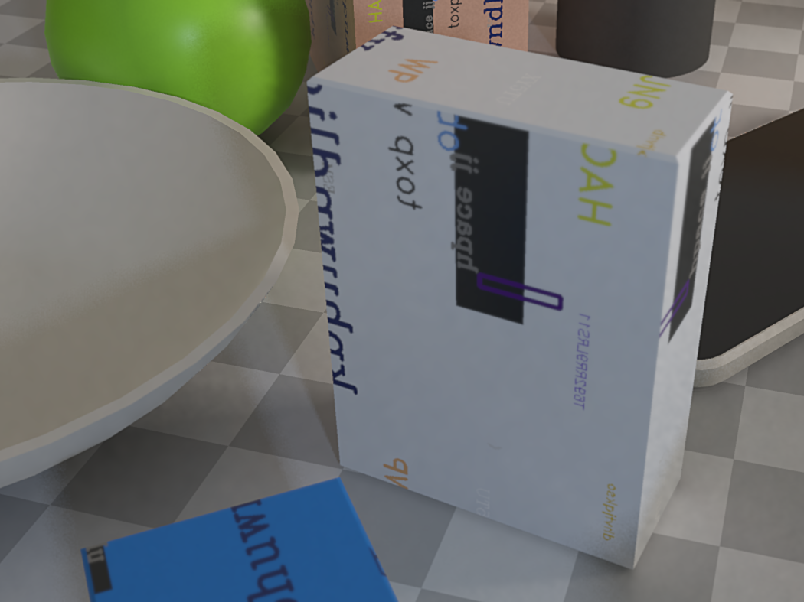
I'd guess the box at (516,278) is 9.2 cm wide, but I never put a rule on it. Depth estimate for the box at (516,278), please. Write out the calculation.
True span ≈ 7.2 cm
Edges: (323, 271), (700, 323)
Span in pixels = sqrt((700 - 323)^2 + (323 - 271)^2) = 381 px
Focal length ≈ 1150 px
Distance from the camera = focal length * true span / span in pixels = 1150 * 7.2 / 381 = 21.7 cm
